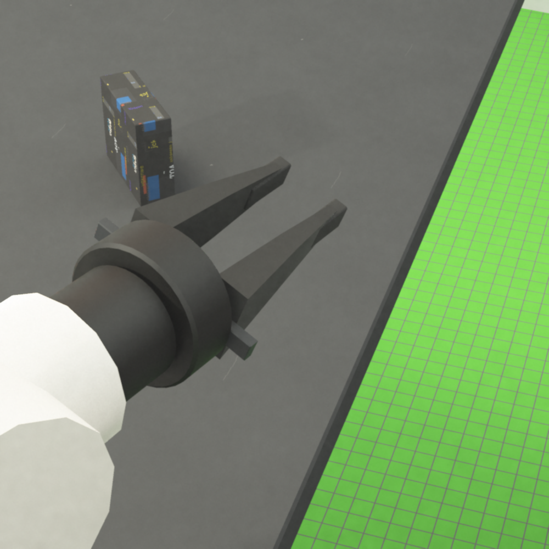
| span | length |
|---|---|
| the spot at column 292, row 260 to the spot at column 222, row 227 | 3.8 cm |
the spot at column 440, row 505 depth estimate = 160.2 cm
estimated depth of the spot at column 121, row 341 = 43.4 cm
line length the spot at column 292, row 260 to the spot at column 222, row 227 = 3.8 cm
